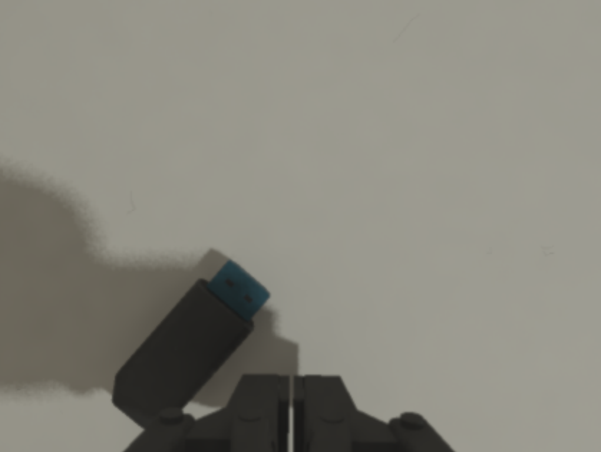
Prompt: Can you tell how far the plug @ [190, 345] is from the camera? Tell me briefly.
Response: Looks like 0.134 m.

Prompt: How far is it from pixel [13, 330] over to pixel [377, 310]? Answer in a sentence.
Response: The distance is about 0.097 m.

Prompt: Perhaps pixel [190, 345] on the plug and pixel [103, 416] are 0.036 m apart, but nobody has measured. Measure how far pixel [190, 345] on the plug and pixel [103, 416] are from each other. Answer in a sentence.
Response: I'd say 0.035 m.

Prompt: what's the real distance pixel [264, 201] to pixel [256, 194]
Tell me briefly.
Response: Close to 0.003 m.

